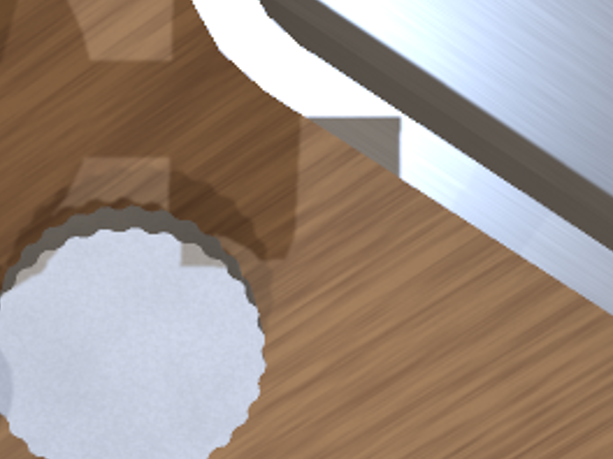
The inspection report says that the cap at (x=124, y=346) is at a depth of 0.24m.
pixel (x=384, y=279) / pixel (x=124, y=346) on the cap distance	0.058m.
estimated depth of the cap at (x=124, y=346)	0.24m.
